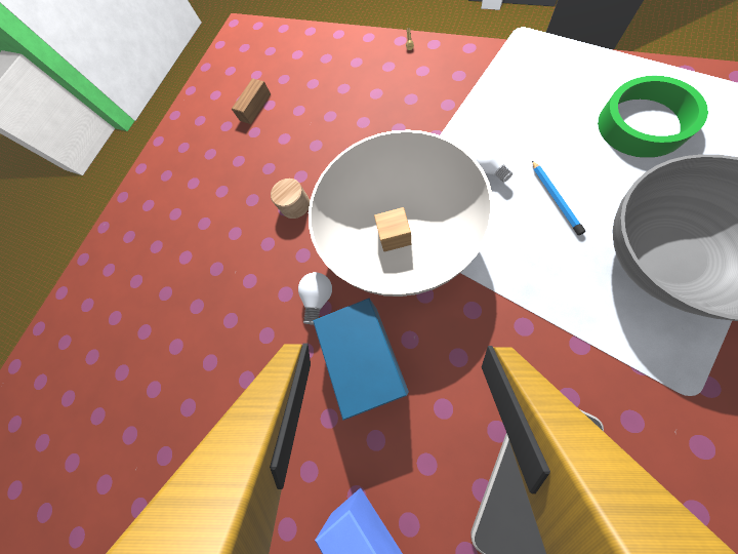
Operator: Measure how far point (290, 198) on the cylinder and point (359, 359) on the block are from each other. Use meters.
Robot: around 0.212m
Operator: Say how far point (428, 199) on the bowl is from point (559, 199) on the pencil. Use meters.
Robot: around 0.142m
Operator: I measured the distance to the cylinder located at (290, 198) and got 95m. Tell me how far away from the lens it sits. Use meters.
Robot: 95m can't be right. It looks like about 0.361m.
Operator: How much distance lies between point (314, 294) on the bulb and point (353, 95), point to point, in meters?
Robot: around 0.31m
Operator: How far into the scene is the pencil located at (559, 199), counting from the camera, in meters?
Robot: around 0.331m
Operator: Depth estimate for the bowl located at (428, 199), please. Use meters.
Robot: around 0.353m
